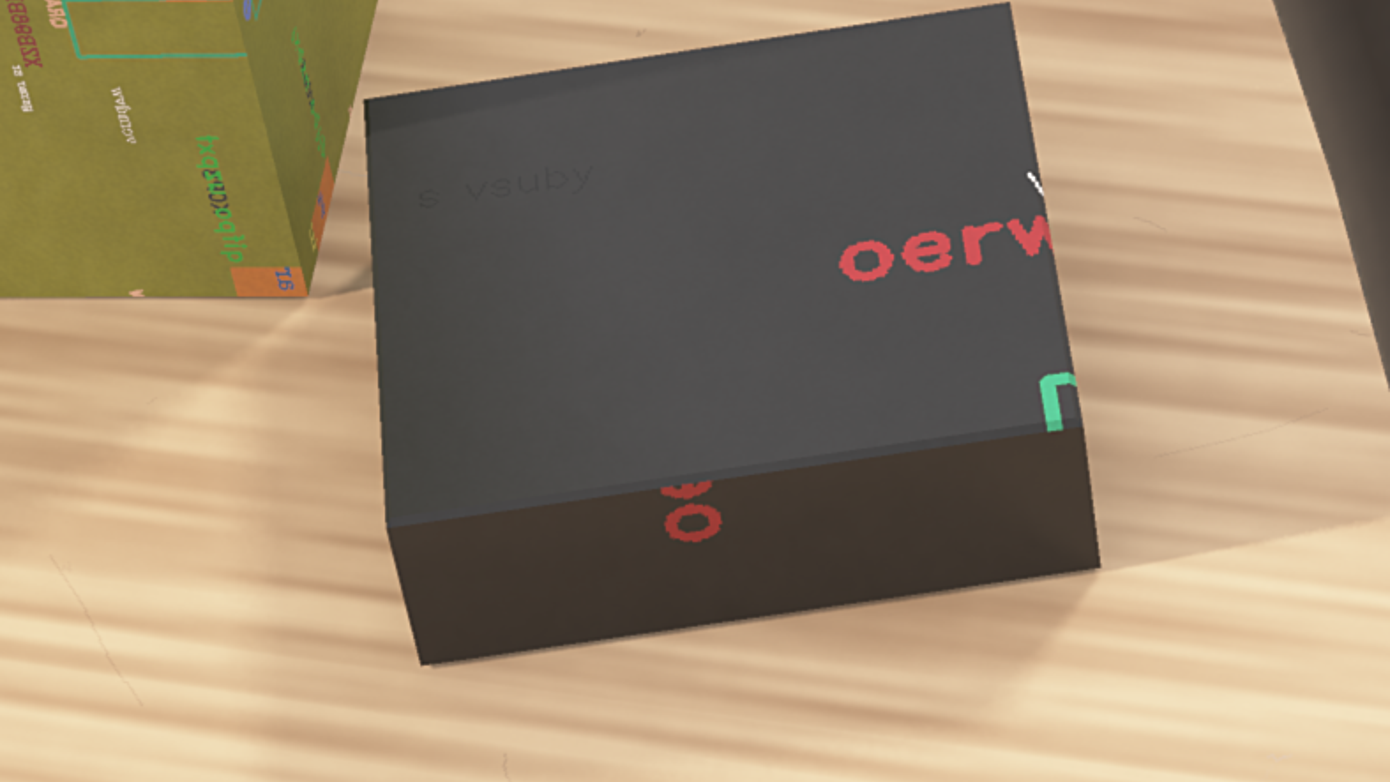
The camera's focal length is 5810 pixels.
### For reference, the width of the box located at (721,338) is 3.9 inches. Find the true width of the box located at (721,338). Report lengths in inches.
3.9 inches

